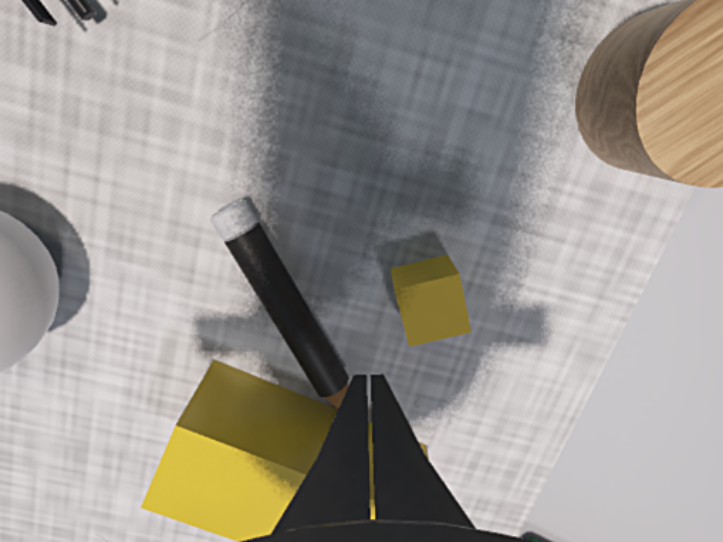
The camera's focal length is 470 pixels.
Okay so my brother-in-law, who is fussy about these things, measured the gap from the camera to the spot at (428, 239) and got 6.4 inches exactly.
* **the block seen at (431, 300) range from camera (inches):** 5.8
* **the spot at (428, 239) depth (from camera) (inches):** 6.4
